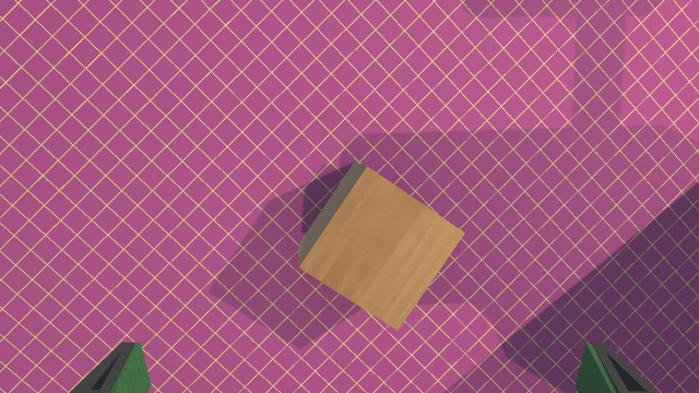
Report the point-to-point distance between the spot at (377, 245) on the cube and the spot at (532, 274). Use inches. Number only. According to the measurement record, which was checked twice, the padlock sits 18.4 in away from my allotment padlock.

3.8

